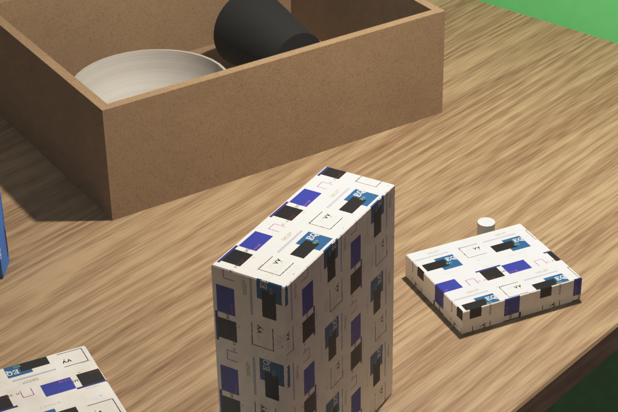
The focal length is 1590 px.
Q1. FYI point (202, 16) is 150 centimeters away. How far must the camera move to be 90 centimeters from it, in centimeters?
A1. 60

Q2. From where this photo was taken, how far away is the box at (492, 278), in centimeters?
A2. 113

